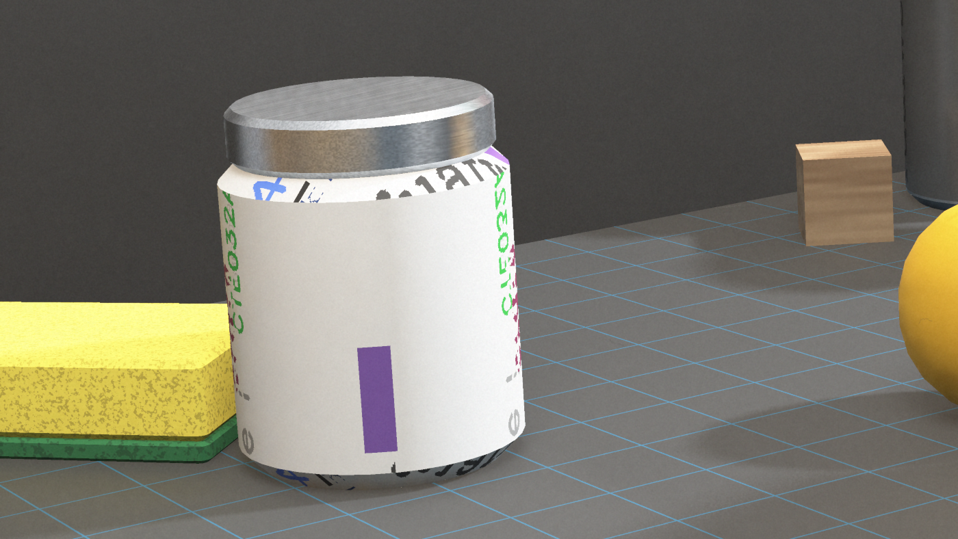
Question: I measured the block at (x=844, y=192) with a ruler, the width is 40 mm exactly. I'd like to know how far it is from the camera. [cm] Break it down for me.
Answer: True span ≈ 4.0 cm (from the question)
Edge pixels: (797, 195), (891, 190)
Span in pixels = √((891 − 797)² + (195 − 190)²) = 94 px
Focal length ≈ 2850 px
Depth = focal length × true span ÷ span in pixels = 2850 × 4.0 ÷ 94 = 121.3 cm
